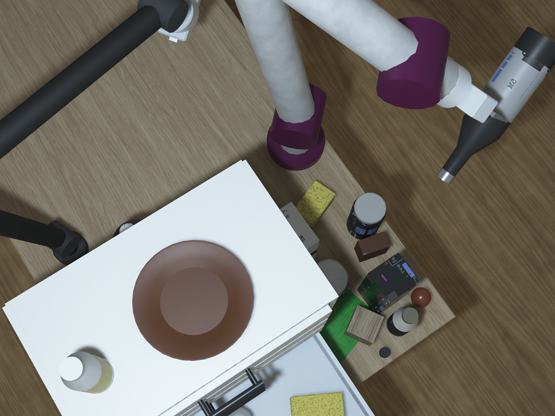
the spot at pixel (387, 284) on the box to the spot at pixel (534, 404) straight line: 1.288m
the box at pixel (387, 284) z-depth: 1.409m
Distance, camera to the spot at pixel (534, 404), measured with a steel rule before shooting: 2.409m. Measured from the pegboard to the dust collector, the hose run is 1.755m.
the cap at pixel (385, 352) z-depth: 1.538m
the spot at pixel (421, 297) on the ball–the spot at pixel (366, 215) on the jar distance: 0.215m
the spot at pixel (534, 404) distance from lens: 2.409m
